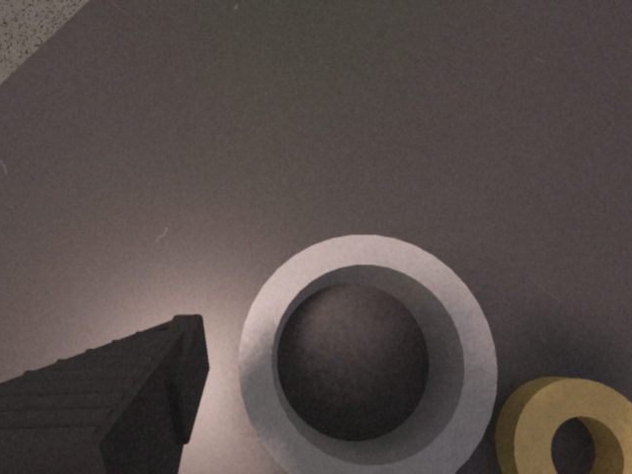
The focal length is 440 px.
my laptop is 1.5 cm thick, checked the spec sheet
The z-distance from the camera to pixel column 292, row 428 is 16.5 cm.
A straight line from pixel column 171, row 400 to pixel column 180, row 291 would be 15.1 cm long.
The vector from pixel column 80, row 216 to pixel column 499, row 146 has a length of 23.6 cm.
